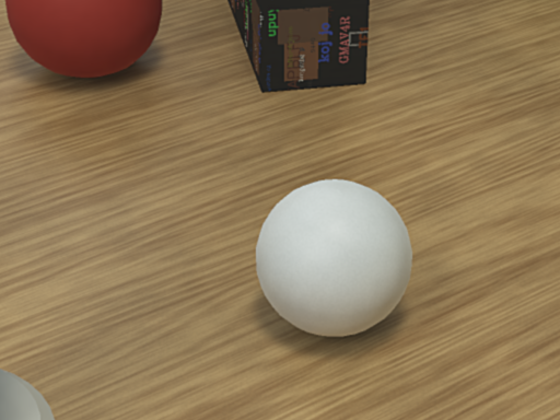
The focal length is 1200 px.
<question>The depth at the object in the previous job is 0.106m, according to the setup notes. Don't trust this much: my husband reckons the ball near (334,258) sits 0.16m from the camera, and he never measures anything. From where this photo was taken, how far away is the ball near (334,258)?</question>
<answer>I'd say 0.407m.</answer>
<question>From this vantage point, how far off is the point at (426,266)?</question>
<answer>Looks like 0.48m.</answer>
